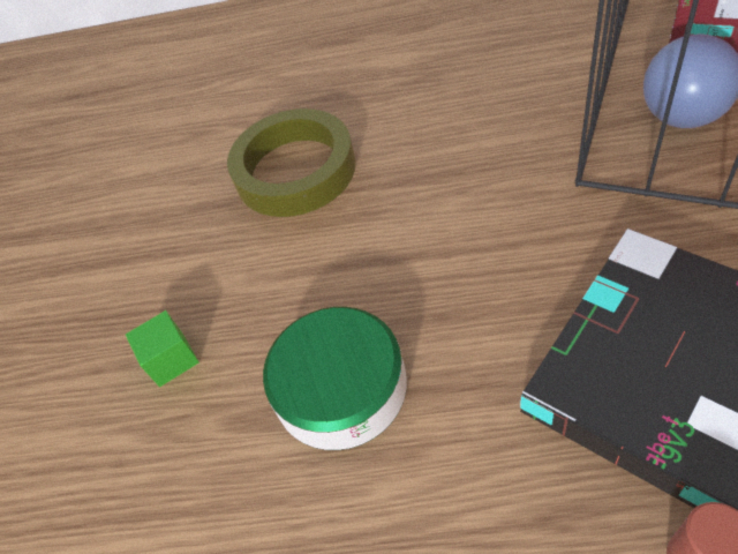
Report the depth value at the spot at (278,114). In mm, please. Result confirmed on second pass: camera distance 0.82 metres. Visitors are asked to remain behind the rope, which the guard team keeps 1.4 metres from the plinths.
820 mm
